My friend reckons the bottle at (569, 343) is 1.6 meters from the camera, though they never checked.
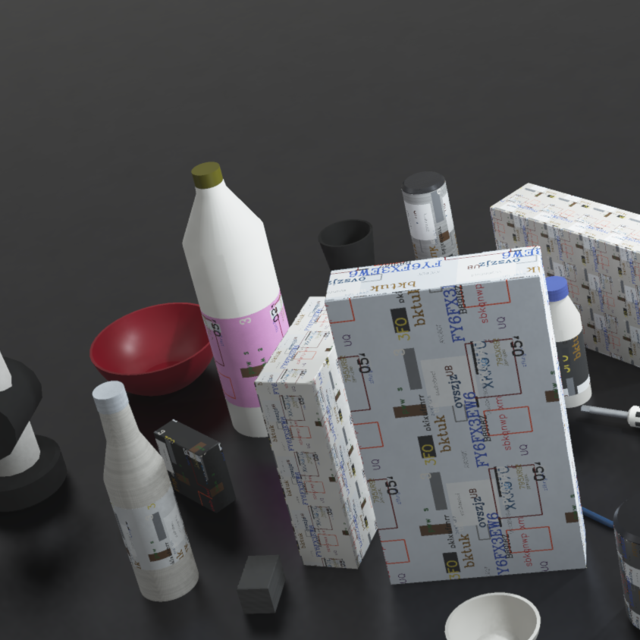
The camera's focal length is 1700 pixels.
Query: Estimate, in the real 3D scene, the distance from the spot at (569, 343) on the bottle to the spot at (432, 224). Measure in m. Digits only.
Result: 0.33
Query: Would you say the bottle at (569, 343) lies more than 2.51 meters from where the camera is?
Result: No.
